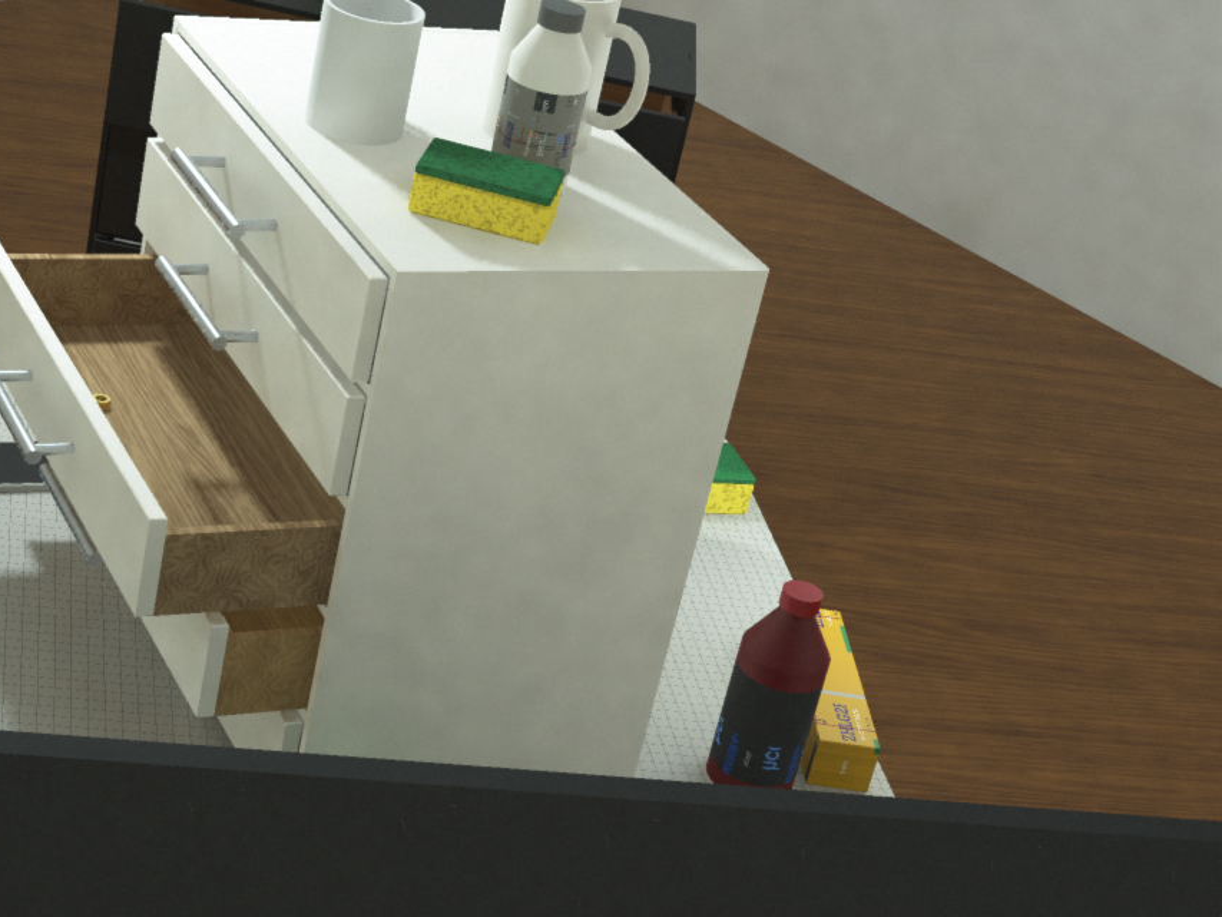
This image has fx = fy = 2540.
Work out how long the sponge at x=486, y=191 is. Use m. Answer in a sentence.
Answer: That's around 0.09 metres.
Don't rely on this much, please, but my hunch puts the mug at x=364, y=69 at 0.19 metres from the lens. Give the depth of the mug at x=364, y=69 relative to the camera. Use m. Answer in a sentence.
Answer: The depth is 1.69 metres.
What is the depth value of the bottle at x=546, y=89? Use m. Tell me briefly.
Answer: 1.66 metres or so.
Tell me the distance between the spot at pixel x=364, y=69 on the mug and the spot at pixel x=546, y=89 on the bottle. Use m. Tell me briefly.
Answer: Just about 0.13 metres.
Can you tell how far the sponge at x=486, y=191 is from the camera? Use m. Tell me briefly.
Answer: 1.61 metres.
